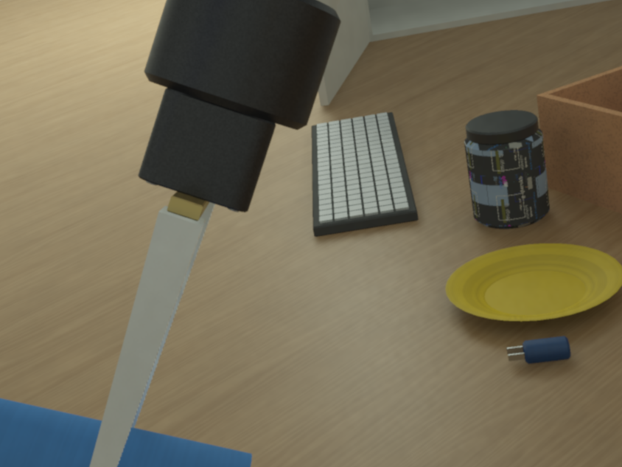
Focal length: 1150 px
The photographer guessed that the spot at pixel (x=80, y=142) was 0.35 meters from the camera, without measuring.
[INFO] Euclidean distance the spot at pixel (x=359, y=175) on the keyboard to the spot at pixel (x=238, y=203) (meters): 1.135
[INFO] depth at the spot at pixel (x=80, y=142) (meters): 2.023
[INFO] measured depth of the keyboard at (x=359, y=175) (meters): 1.565
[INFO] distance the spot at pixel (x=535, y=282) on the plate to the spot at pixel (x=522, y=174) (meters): 0.166
